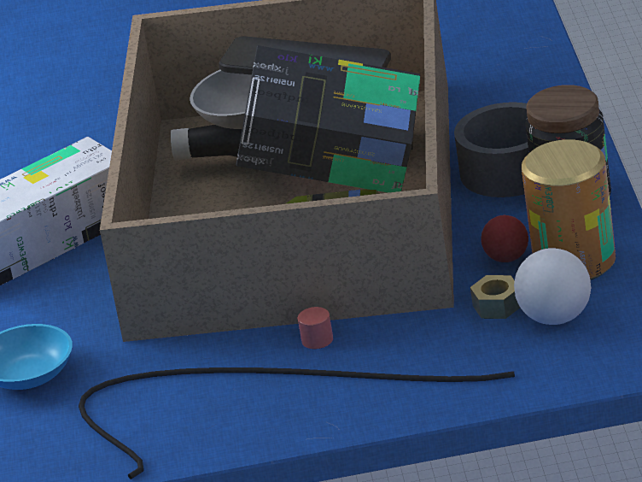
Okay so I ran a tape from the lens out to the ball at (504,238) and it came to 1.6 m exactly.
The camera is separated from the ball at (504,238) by 1.6 m.
